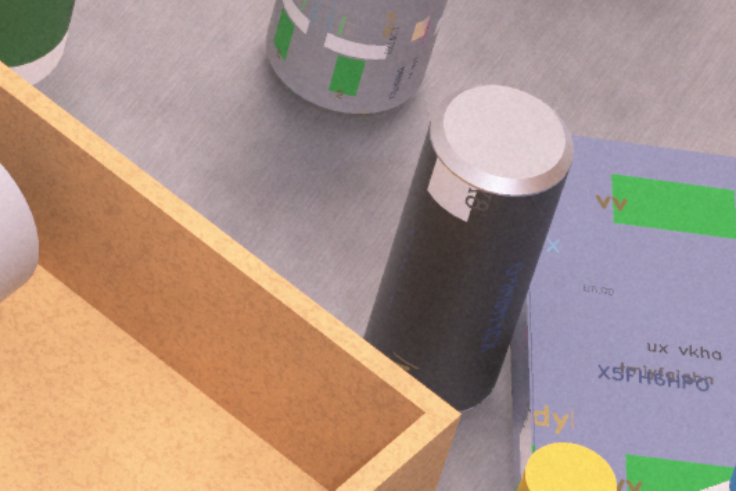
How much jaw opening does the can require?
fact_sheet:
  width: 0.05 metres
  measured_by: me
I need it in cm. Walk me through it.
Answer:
Real size = 5.0 cm (given)
So the width is 5.0 cm.
